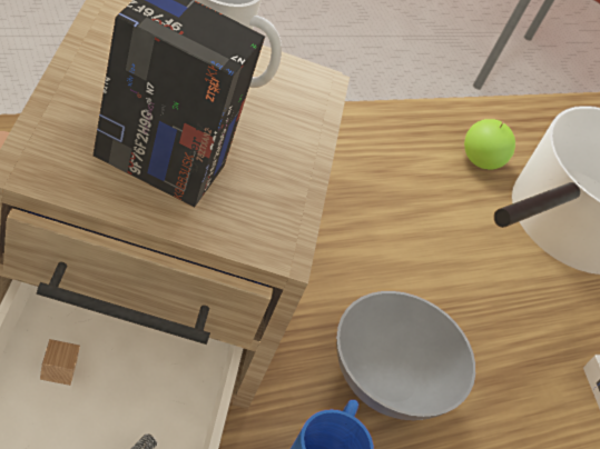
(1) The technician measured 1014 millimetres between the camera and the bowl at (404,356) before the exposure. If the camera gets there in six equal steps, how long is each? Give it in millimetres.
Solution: 169 millimetres
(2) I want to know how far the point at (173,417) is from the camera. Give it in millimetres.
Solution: 870 millimetres
